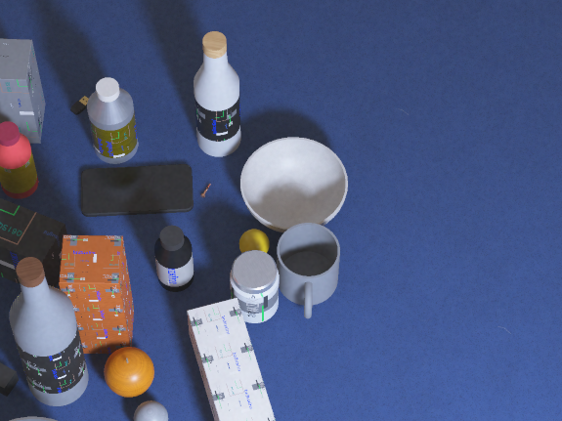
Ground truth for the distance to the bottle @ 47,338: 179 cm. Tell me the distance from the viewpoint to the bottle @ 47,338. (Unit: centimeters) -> 179 cm.
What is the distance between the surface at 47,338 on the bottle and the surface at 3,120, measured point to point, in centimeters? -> Around 38 cm.
